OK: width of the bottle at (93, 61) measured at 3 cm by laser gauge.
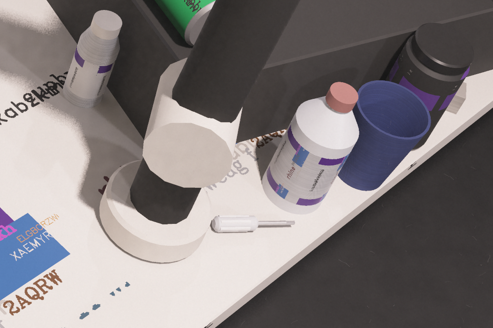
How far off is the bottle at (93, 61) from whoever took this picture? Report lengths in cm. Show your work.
Real size = 3.0 cm (your figure)
Edges: (74, 52), (113, 65)
Apparent size = sqrt((113 - 74)^2 + (65 - 52)^2) = 41 px
Focal length ≈ 1390 px
Distance from the camera = focal length * real size / apparent size = 1390 * 3.0 / 41 = 101.7 cm
